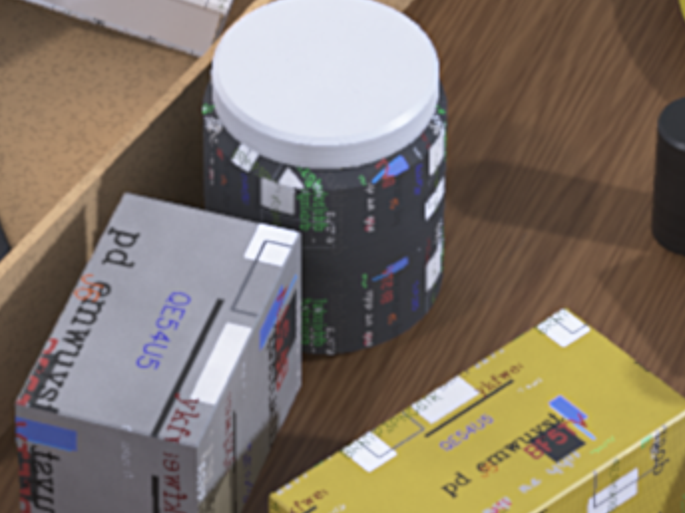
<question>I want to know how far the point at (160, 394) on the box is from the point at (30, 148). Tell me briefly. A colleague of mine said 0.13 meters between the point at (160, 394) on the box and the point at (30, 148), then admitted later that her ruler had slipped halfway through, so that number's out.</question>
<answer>They're about 0.22 meters apart.</answer>
